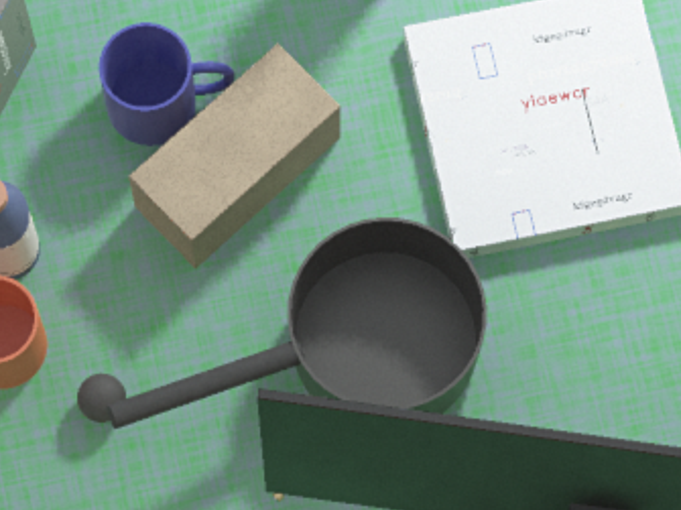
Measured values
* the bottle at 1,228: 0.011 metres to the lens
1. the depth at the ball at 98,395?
2.72 metres
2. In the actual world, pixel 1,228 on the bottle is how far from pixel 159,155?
0.16 metres
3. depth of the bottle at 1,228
That 0.011 metres doesn't fit this picture. I'd estimate 2.67 metres.
